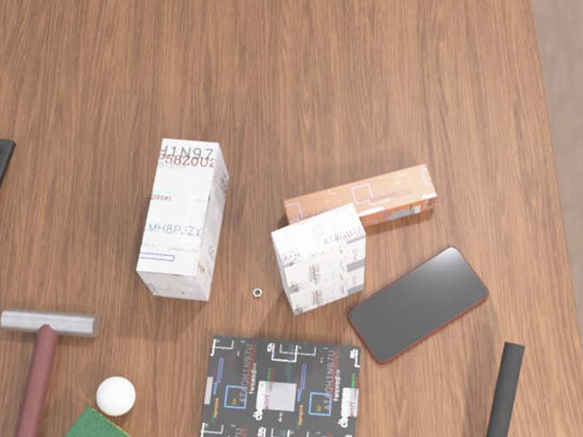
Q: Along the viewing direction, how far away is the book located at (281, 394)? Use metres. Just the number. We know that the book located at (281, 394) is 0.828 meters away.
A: 0.828
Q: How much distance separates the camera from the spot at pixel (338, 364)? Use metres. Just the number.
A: 0.835
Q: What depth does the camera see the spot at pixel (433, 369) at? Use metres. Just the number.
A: 0.843
